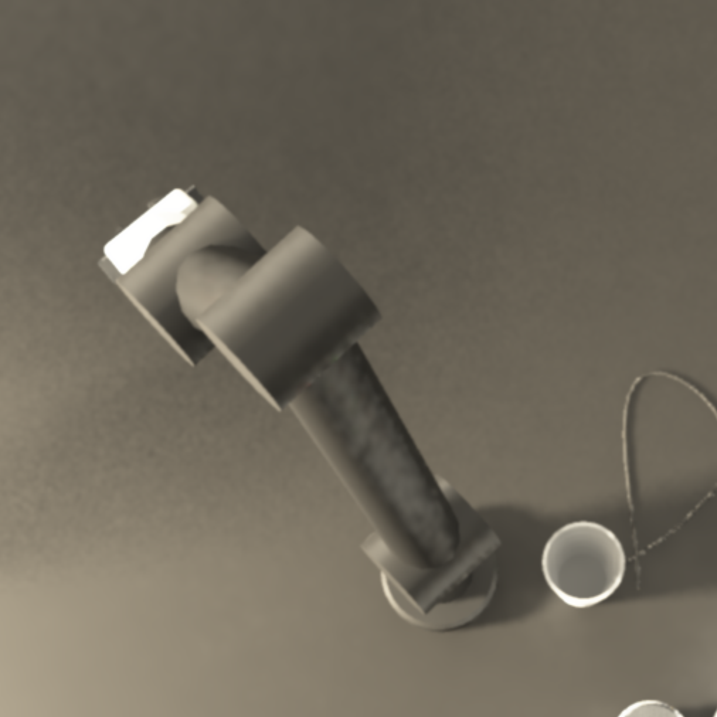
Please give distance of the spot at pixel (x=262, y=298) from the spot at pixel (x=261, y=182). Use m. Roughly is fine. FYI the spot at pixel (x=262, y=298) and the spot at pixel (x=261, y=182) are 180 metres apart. Roughly 0.8 metres. The 180 metres figure must have the wrong number or unit.
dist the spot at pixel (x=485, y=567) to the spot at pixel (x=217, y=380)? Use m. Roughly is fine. About 0.3 metres
